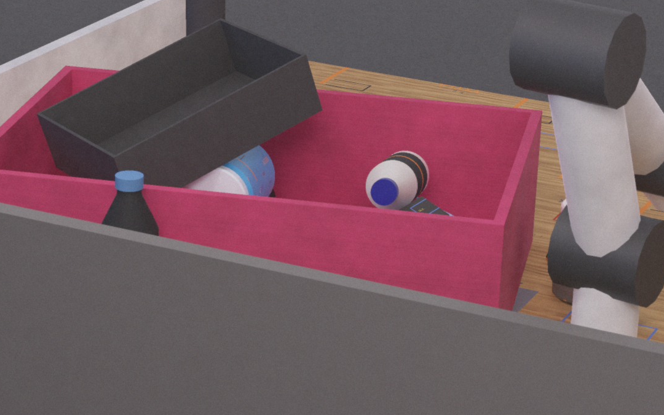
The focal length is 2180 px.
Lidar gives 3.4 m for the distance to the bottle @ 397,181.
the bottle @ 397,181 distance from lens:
3.4 m
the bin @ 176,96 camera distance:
3.6 m
